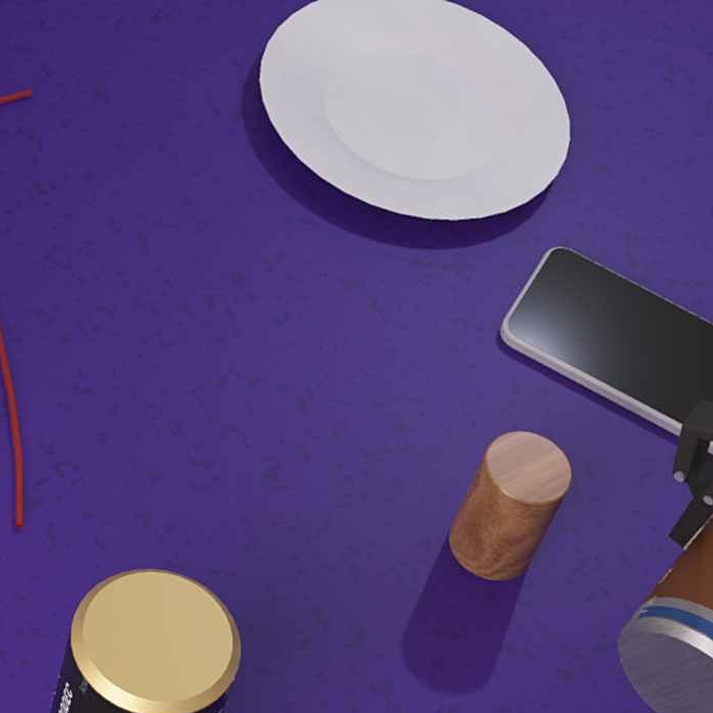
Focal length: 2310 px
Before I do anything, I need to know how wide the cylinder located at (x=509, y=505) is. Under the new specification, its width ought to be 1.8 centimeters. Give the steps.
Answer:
Distance from the camera ≈ 105.1 cm
Edge pixels: (470, 486), (549, 525)
Apparent size = √((549 - 470)² + (525 - 486)²) = 88 px
Real size = distance from the camera · apparent size / focal length = 105.1 · 88 / 2310 = 4.0 cm
